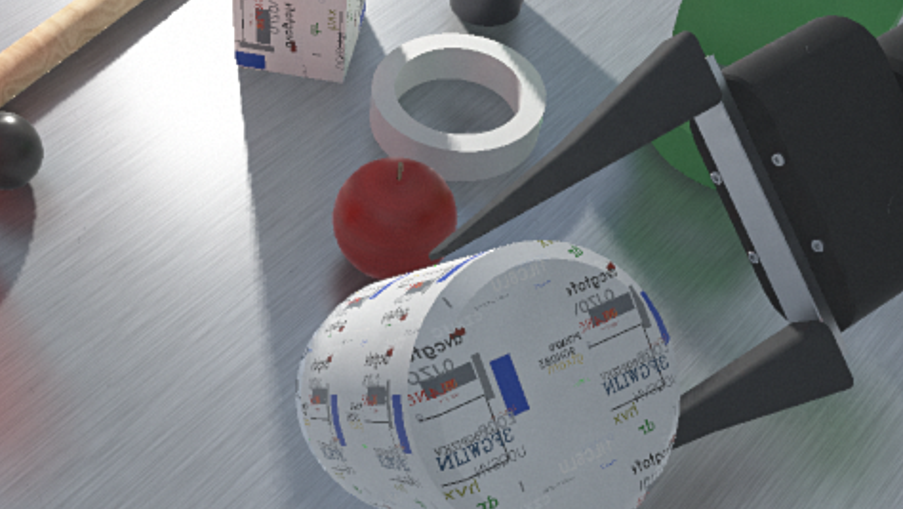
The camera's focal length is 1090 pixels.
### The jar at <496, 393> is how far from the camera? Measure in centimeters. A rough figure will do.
29 cm

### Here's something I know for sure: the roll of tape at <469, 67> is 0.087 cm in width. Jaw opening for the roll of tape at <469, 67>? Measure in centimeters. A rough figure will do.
About 10 cm, going by the photo. Is 0.087 cm a typo?

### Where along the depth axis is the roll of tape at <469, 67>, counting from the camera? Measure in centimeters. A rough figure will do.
67 cm

